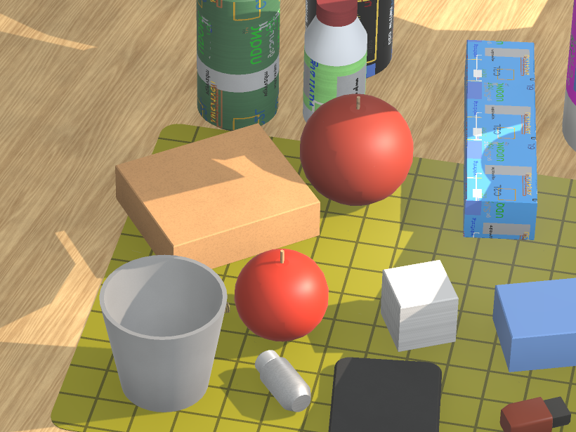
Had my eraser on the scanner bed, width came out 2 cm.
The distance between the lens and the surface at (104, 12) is 232 cm.
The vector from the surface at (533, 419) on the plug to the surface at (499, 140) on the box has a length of 27 cm.
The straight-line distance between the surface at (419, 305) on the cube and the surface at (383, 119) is 17 cm.
